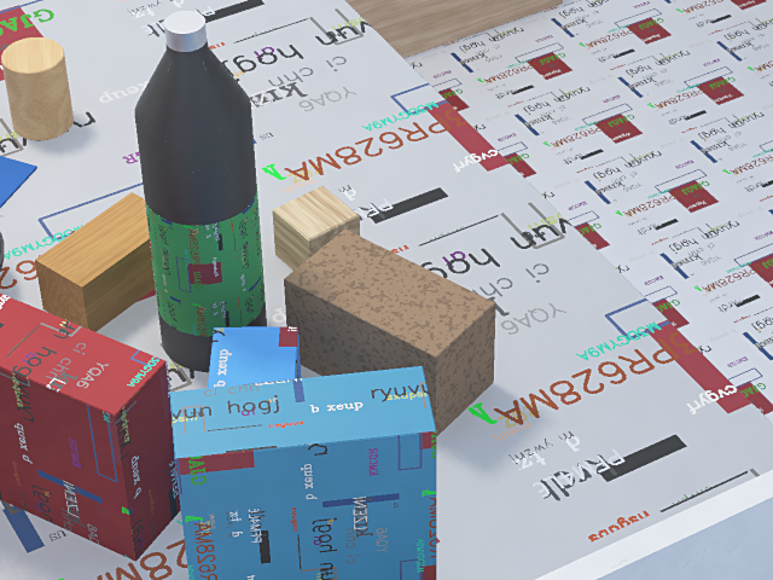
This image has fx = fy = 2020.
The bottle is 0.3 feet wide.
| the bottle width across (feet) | 0.3 |
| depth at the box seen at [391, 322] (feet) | 5.4 |
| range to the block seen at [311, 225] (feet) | 5.9 |
